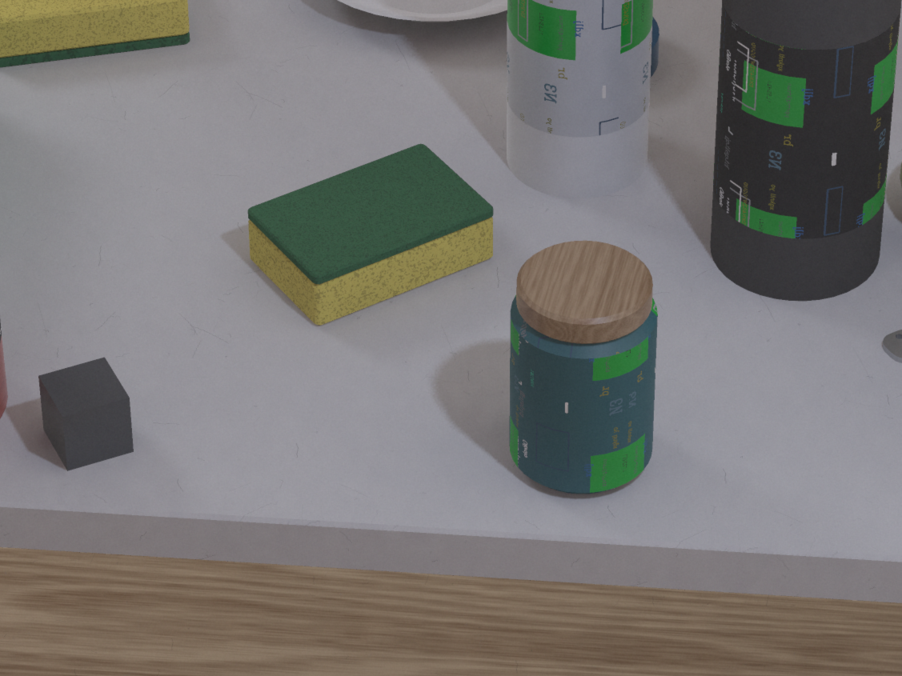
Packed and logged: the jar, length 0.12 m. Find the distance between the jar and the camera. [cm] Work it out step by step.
Actual span ≈ 12.0 cm (given)
Endpoints: (577, 493), (586, 241)
Apparent span = √((586 - 577)² + (493 - 241)²) = 252 px
Focal length ≈ 3710 px
Distance from the camera = focal length · actual span / apparent span = 3710 · 12.0 / 252 = 176.7 cm
